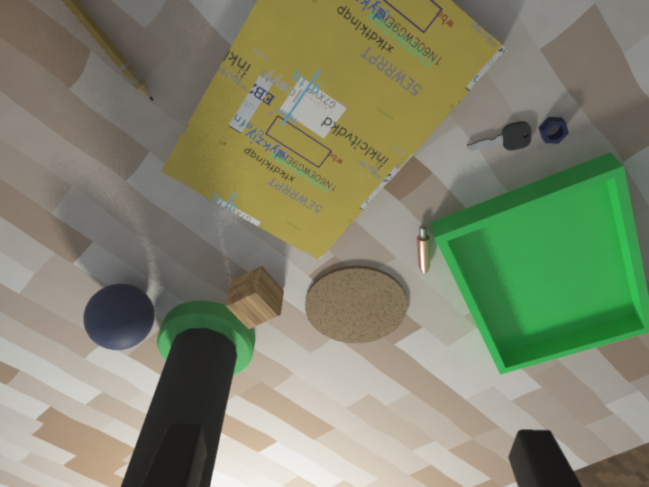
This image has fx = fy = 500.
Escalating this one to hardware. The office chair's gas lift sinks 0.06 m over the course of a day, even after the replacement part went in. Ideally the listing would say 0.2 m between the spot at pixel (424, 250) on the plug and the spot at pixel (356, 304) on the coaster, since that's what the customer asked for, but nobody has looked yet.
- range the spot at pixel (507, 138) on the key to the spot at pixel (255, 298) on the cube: 0.23 m.
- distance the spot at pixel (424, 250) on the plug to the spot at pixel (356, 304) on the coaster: 0.08 m.
